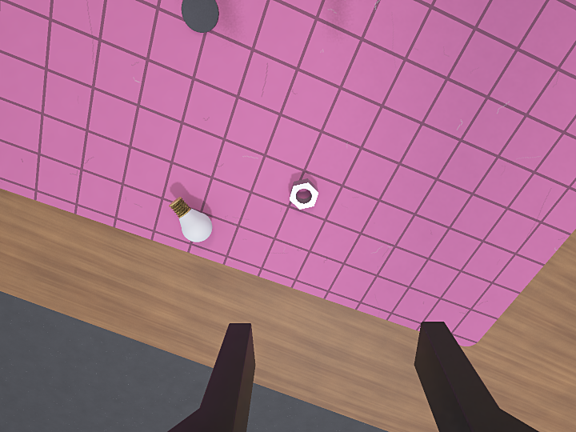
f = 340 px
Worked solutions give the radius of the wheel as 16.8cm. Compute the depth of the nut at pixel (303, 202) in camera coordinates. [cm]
roughly 26.1cm

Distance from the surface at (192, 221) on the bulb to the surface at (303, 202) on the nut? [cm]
roughly 8.5cm

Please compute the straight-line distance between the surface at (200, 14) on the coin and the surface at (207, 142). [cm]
roughly 8cm

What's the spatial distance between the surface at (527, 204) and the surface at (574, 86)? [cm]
roughly 8.5cm

